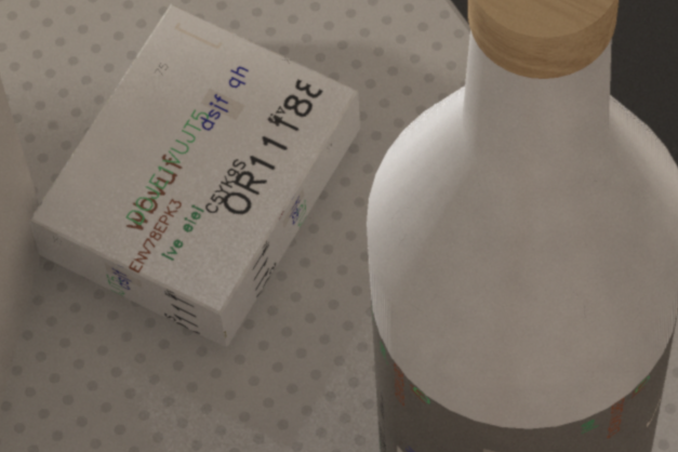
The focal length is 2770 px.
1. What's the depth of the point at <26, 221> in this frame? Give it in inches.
~32.6 inches
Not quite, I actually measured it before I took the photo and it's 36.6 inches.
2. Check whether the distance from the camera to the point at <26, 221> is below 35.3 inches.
no
